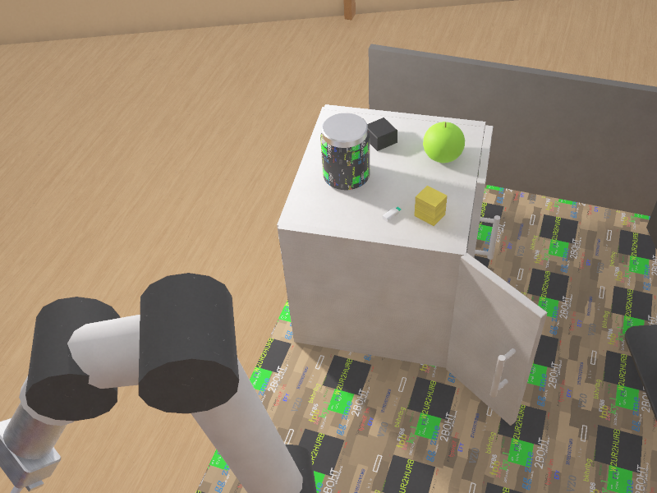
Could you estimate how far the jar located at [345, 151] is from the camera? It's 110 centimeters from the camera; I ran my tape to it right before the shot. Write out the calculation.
Depth ≈ 110.0 cm (your figure)
There's nothing to calculate: the depth is 110.0 cm.
